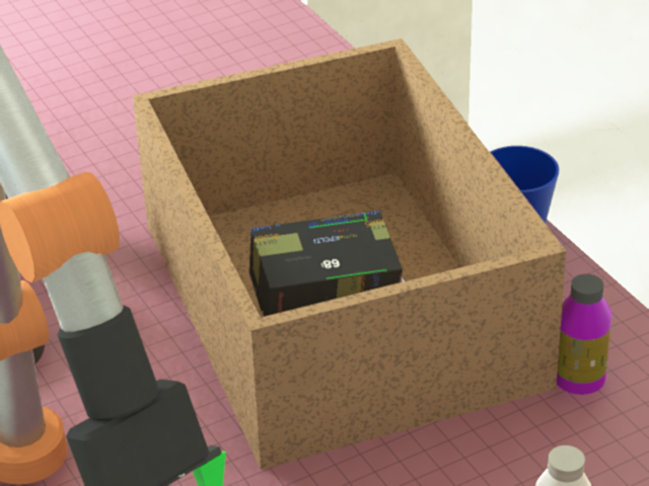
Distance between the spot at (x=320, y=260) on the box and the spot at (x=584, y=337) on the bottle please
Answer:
257 mm
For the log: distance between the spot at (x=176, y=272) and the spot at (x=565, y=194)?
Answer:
1567 mm
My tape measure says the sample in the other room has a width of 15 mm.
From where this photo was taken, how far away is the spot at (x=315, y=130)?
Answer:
1879 mm
